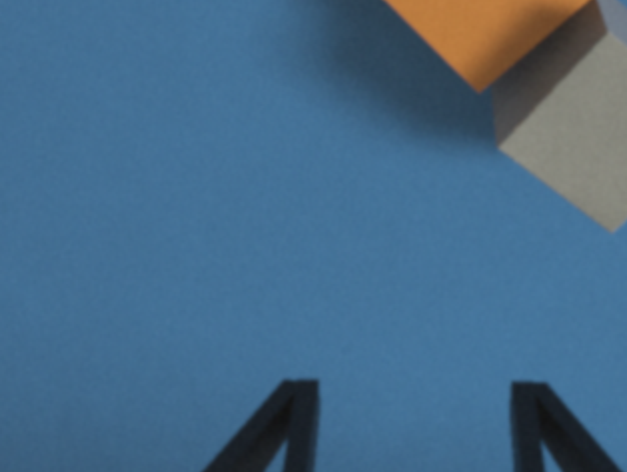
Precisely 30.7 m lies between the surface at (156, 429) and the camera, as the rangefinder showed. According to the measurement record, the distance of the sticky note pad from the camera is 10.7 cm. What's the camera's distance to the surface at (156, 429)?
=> It looks closer to 30.7 cm, so I'd double-check that 30.7 m.
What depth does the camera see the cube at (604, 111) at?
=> 21.3 cm
